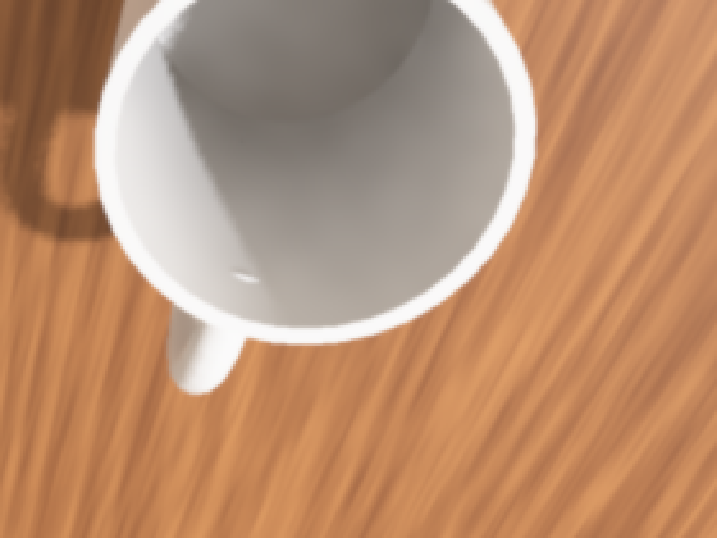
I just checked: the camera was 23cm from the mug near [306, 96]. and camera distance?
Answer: The depth is 23cm.
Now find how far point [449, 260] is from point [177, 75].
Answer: I get 8cm.
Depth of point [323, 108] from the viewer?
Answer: The depth is 23cm.
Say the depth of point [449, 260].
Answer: That's 17cm.
